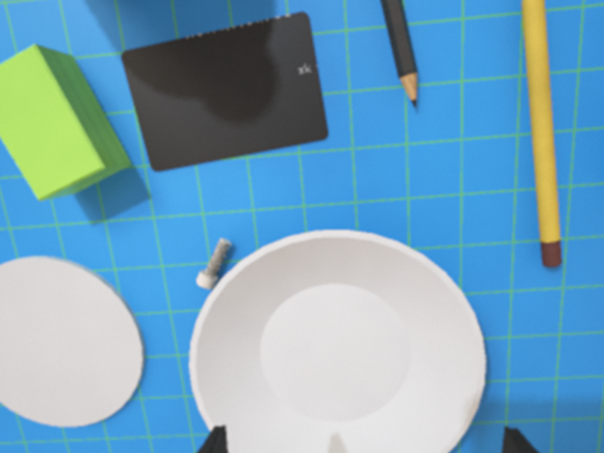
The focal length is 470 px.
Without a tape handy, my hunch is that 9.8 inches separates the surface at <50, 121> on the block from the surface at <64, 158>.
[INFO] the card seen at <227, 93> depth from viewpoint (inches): 8.7
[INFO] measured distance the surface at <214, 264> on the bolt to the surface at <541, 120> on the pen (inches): 6.3
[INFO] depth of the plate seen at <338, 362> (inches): 9.3
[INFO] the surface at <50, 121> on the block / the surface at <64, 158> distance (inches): 0.6
